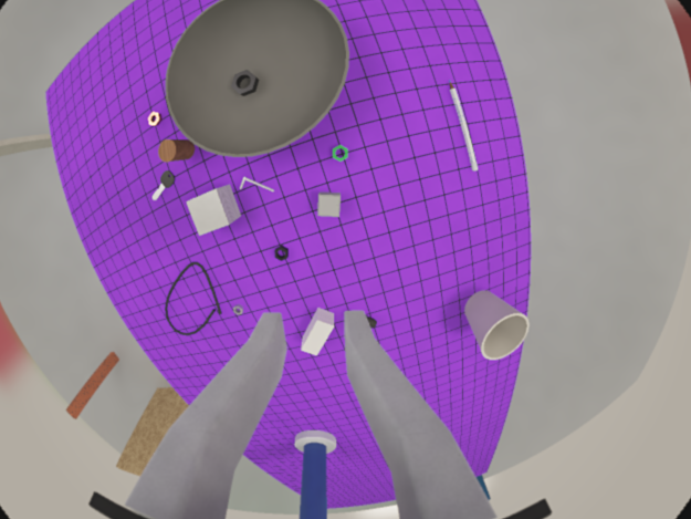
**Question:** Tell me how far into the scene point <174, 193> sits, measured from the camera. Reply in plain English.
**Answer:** Looks like 278 millimeters.

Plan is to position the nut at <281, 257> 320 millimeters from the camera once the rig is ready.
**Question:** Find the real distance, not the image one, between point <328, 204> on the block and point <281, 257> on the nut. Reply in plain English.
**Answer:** Straight line: 92 millimeters.

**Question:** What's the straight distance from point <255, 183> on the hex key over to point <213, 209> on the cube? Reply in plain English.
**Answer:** Approximately 58 millimeters.

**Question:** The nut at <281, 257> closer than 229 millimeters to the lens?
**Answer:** nope

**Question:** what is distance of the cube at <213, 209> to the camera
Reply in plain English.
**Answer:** The camera is 251 millimeters from the cube at <213, 209>.

